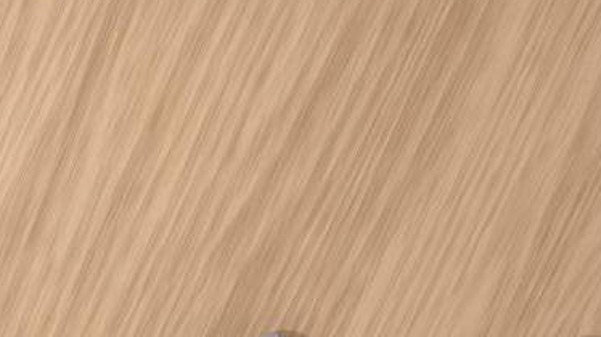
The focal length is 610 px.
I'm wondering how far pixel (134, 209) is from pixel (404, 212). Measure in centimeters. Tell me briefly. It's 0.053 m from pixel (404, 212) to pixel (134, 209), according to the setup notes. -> 5.3 centimetres
